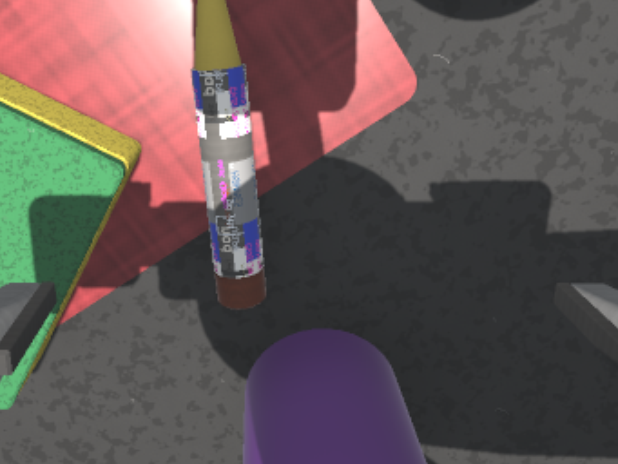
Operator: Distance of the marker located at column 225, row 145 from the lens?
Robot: 7.6 inches
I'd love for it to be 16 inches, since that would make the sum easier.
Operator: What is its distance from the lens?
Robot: 7.6 inches
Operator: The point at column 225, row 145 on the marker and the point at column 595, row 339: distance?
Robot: 5 inches
